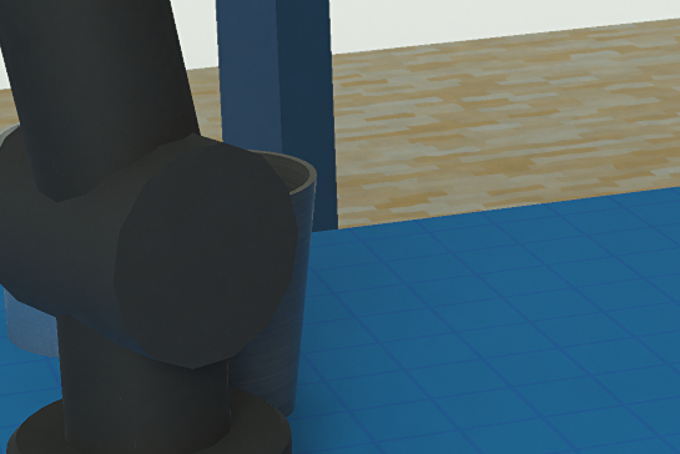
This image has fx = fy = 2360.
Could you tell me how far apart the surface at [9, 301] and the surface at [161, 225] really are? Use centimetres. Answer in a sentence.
A string stretched from the surface at [9, 301] to the surface at [161, 225] would measure 28.8 centimeters.
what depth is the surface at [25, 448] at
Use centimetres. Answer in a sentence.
The surface at [25, 448] has a depth from the camera of 92.7 centimeters.
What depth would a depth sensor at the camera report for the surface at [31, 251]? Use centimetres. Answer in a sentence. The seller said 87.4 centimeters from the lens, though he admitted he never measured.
The surface at [31, 251] sits 89.5 centimeters from the camera.
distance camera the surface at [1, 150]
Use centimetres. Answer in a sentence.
The camera sees the surface at [1, 150] at a depth of 92.2 centimeters.
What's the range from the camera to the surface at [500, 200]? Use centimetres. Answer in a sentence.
The z-distance from the camera to the surface at [500, 200] is 450.2 centimeters.
